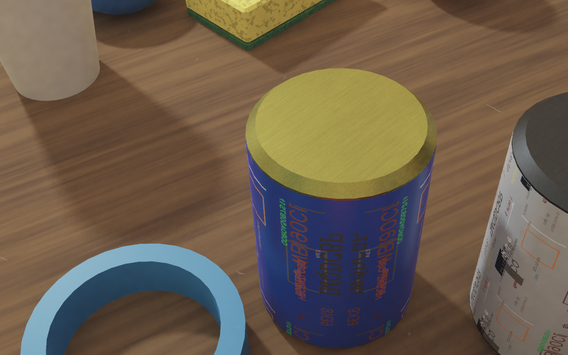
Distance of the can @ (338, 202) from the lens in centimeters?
About 25 centimetres.
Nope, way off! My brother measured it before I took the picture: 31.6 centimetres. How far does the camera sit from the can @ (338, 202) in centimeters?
31.6 centimetres.
